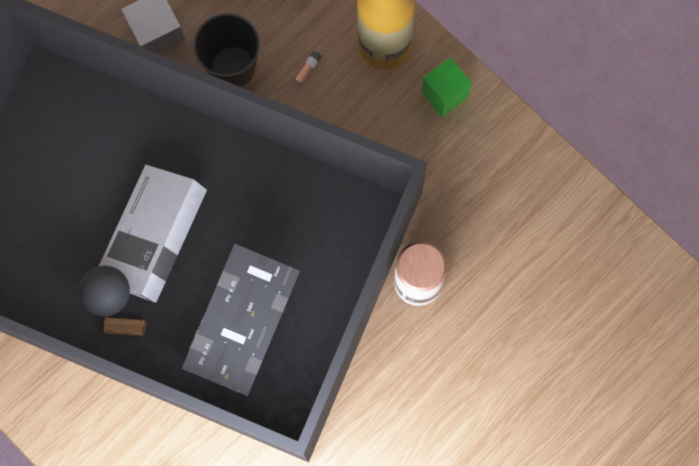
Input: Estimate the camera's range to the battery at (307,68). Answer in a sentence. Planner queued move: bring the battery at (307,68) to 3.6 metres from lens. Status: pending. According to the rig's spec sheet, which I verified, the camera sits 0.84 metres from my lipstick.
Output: Measured from the camera, the battery at (307,68) is 2.11 metres away.
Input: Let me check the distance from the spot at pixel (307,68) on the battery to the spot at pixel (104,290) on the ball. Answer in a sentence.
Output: A string stretched from the spot at pixel (307,68) on the battery to the spot at pixel (104,290) on the ball would measure 0.43 metres.
